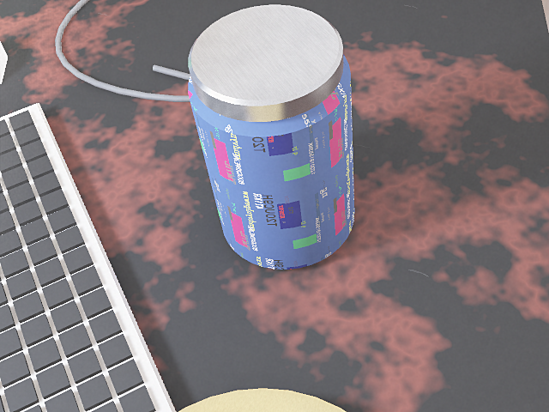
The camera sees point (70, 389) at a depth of 416 mm.
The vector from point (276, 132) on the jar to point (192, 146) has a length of 190 mm.
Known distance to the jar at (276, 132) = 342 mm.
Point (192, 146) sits 505 mm from the camera.
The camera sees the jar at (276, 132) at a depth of 342 mm.
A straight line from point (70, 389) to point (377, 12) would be 368 mm long.
